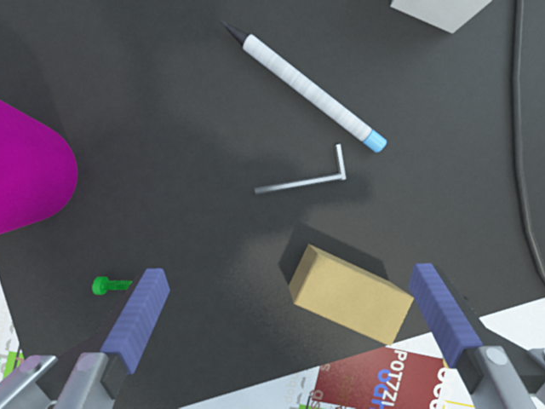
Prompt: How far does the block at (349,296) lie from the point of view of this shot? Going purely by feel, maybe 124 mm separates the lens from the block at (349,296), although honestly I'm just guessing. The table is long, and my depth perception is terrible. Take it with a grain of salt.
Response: 148 mm

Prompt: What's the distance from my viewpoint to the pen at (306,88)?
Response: 164 mm

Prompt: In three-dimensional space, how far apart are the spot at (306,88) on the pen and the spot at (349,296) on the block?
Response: 117 mm

